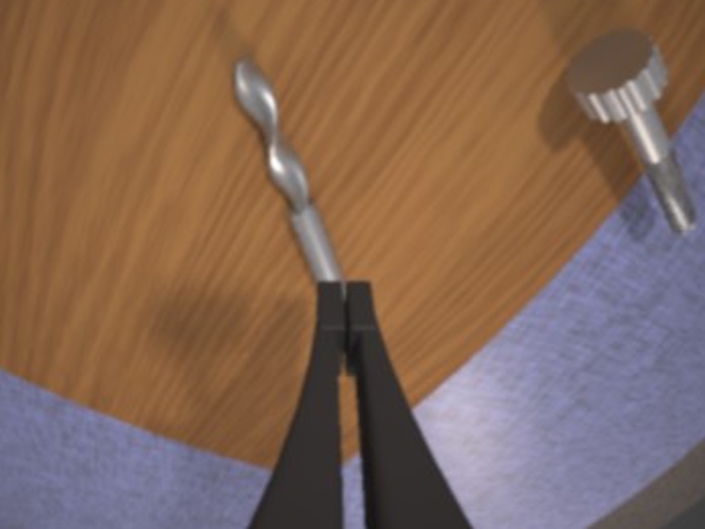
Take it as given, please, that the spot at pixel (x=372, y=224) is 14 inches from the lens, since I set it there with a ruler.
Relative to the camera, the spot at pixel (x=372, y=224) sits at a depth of 14 inches.
